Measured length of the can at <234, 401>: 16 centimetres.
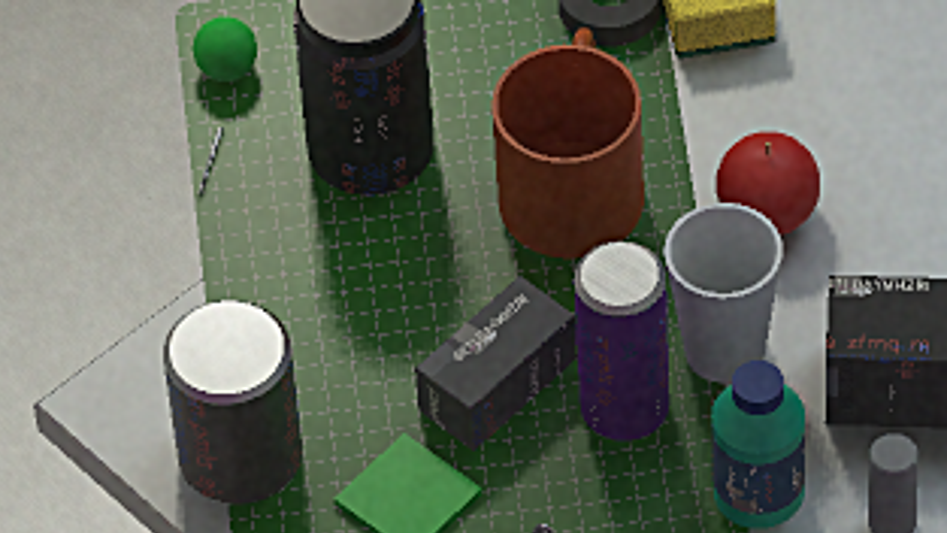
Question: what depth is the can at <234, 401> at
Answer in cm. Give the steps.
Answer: Real size = 16.0 cm (as stated)
Opposite edges: (219, 301), (248, 502)
Apparent size = sqrt((248 - 219)^2 + (502 - 301)^2) = 203 px
Focal length: about 6340 px
Depth = focal length * real size / apparent size = 6340 * 16.0 / 203 = 499.7 cm
